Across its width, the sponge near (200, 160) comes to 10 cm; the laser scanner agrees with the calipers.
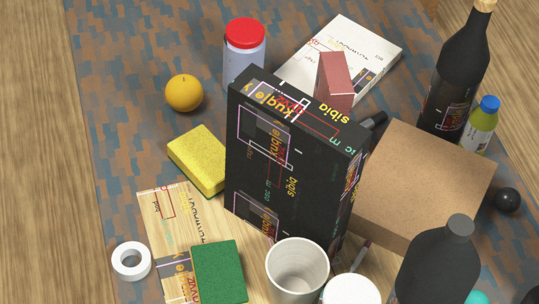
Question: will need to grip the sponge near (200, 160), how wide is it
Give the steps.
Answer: Real size ≈ 10.0 cm, as given
So the width is 10.0 cm.
